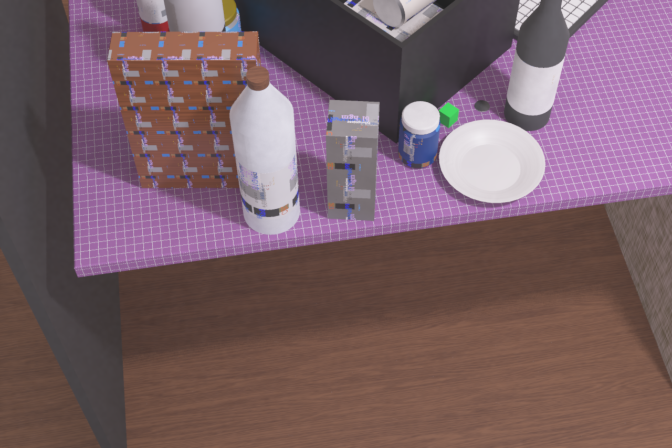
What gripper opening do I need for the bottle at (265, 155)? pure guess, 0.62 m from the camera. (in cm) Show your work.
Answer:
Depth ≈ 145.0 cm
Edge pixels: (234, 152), (295, 147)
Span in the image = √((295 − 234)² + (152 − 147)²) = 61 px
Focal length ≈ 1030 px
Actual span = depth × span in the image ÷ focal length = 145.0 × 61 ÷ 1030 = 8.6 cm
